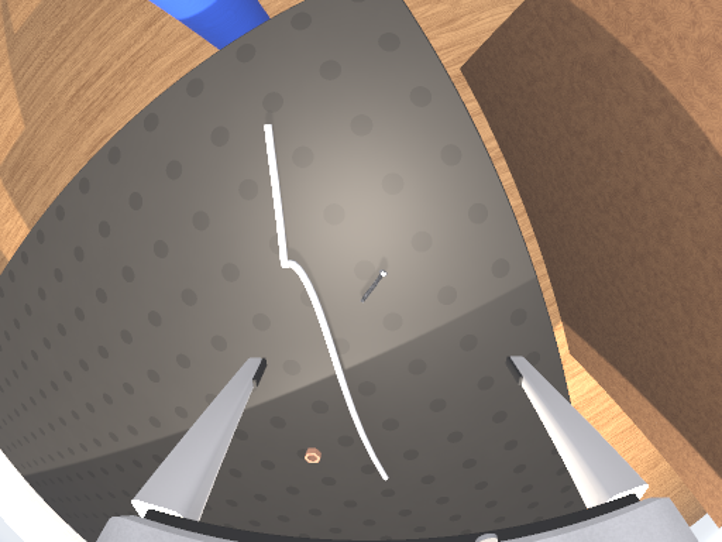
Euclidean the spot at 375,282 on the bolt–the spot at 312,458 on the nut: 221 mm
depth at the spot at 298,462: 364 mm
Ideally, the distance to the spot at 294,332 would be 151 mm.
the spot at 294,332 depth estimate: 315 mm
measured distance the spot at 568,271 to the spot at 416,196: 877 mm
